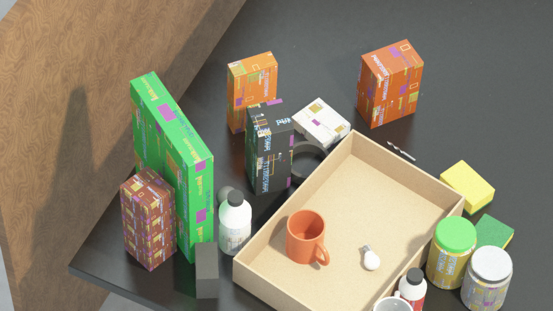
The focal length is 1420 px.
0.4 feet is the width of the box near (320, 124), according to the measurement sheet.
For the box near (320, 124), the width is 0.4 feet.
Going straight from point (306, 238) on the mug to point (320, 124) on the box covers 1.1 feet.
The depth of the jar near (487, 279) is 10.4 feet.
